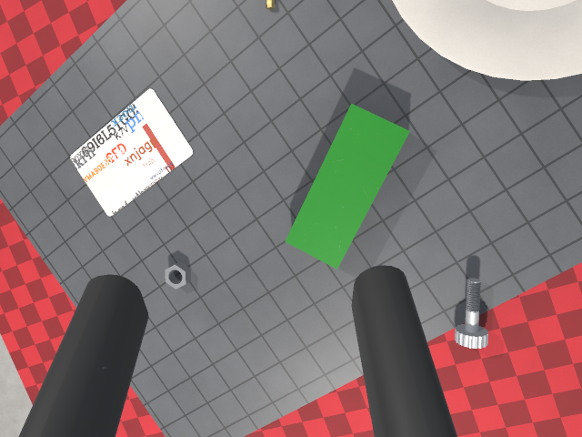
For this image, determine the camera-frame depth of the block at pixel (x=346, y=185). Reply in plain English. Looks like 25.7 cm.
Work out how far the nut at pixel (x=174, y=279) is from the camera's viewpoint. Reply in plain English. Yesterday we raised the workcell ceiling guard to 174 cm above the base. Around 31.4 cm.
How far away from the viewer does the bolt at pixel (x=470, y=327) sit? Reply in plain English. Approximately 26.2 cm.
